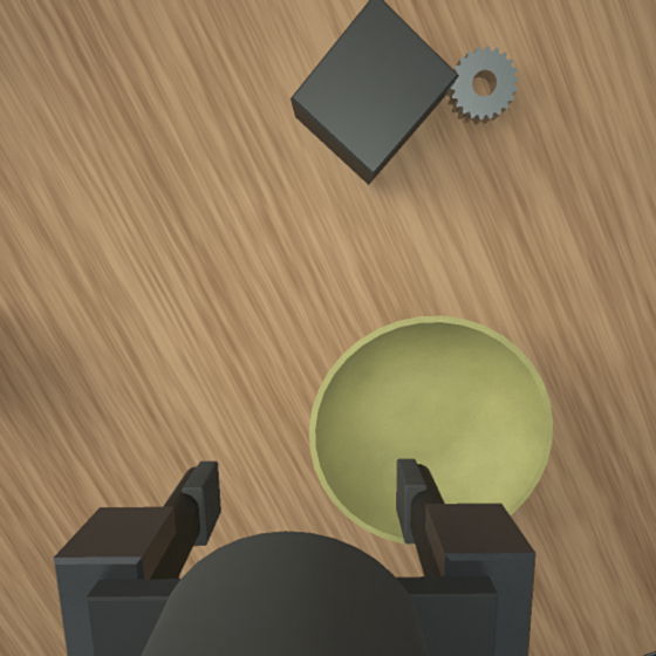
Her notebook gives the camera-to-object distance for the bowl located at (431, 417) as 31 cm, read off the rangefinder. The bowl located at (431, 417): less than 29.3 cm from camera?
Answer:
Nope.
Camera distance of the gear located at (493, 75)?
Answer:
Around 26.8 cm.
